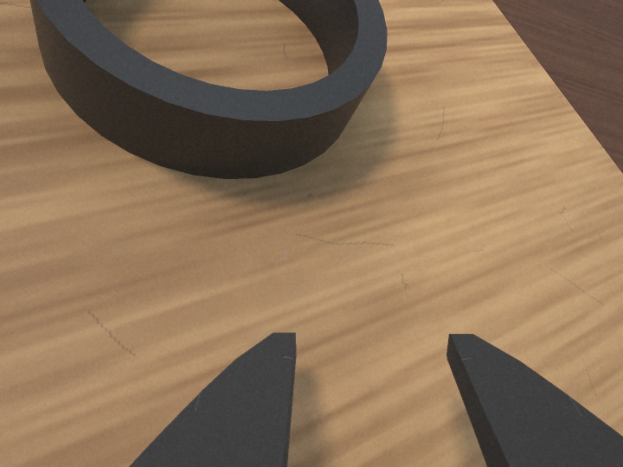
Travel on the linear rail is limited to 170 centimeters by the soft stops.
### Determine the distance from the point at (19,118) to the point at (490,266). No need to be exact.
about 13 centimeters

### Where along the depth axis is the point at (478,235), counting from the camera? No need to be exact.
about 15 centimeters

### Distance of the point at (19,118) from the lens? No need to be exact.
about 11 centimeters

